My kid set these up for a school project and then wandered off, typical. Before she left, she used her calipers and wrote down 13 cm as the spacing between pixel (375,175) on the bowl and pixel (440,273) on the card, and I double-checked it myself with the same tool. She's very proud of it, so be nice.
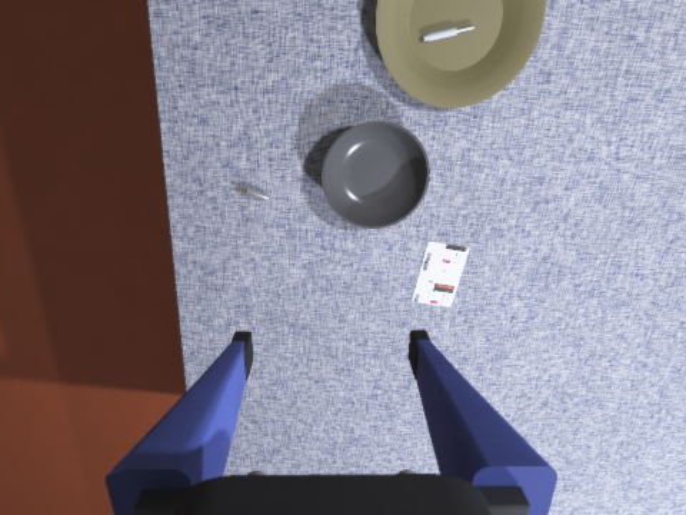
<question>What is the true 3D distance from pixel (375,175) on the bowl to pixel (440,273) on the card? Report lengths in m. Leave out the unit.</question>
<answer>0.13</answer>
